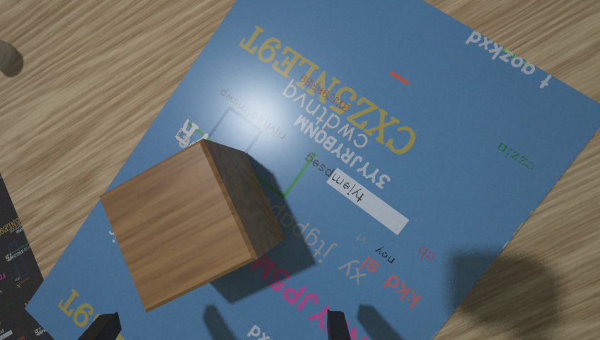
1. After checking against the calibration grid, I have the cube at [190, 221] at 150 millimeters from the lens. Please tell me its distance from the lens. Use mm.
Based on your figure, 150 millimeters.
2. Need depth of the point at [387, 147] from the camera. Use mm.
The camera is 197 millimeters from the point at [387, 147].
